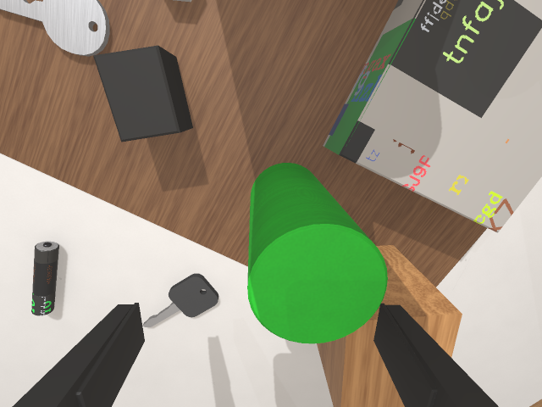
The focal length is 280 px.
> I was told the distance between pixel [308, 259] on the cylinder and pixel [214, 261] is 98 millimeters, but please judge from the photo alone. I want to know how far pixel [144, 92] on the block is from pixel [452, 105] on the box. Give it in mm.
Approximately 124 millimeters.
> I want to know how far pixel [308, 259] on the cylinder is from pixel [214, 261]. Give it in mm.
Approximately 105 millimeters.
